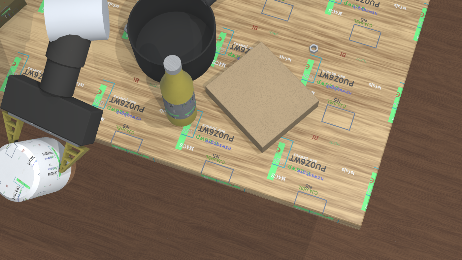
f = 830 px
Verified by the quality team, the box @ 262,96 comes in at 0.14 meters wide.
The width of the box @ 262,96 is 0.14 meters.
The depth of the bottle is 1.21 meters.
